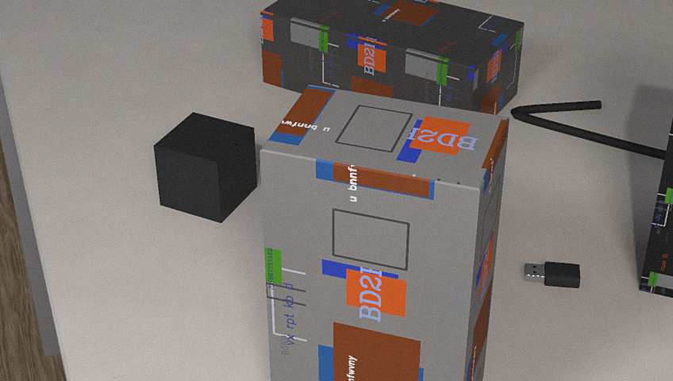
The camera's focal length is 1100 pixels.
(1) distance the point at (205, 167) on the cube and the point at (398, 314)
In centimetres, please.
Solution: 23.3 centimetres
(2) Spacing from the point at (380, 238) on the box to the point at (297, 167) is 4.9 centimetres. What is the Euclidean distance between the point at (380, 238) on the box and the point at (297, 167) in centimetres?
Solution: 4.9 centimetres
